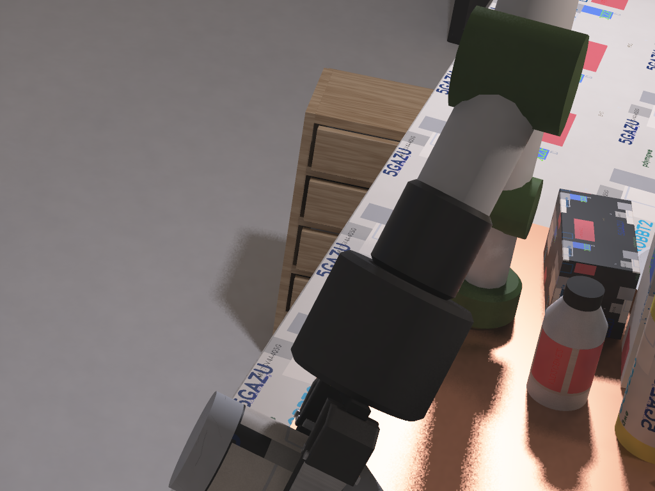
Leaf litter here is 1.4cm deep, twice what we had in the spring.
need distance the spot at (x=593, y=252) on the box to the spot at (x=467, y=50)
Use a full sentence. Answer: As the crow flies, the spot at (x=593, y=252) on the box to the spot at (x=467, y=50) is 60.1cm.
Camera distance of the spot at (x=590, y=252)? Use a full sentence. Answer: Relative to the camera, the spot at (x=590, y=252) sits at a depth of 131.9cm.
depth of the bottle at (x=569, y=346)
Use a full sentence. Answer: The distance between the lens and the bottle at (x=569, y=346) is 121.1cm.
